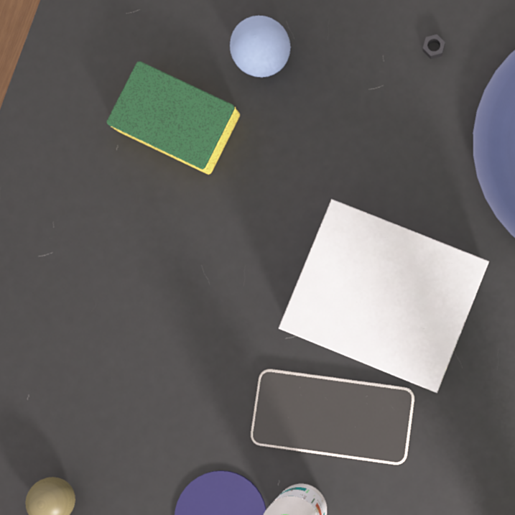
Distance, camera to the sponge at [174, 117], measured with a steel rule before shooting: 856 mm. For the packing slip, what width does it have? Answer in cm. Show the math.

Distance from the camera ≈ 85.6 cm (from the question)
Edges: (158, 150), (189, 84)
Apparent span = √((189 − 158)² + (150 − 84)²) = 73 px
Focal length ≈ 910 px
Physical span = distance from the camera × apparent span / focal length = 85.6 × 73 / 910 = 6.9 cm
